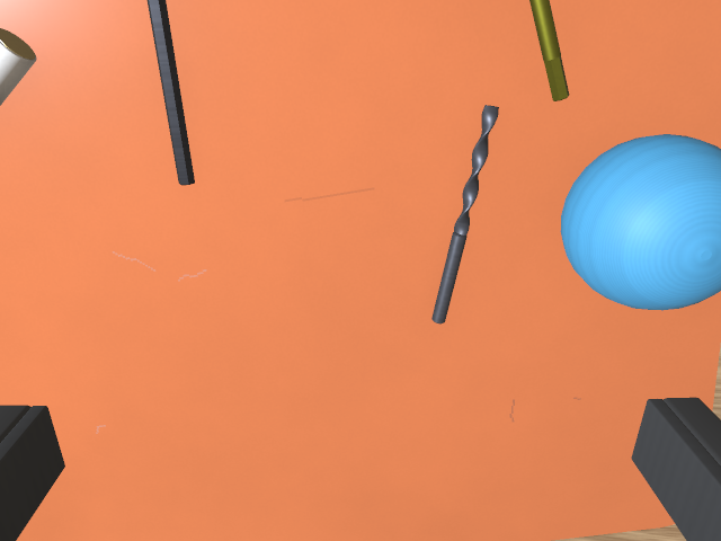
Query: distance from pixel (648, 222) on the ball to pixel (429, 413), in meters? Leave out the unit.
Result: 0.097
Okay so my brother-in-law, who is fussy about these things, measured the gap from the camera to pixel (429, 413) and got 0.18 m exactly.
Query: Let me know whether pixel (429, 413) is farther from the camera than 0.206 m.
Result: Nope.
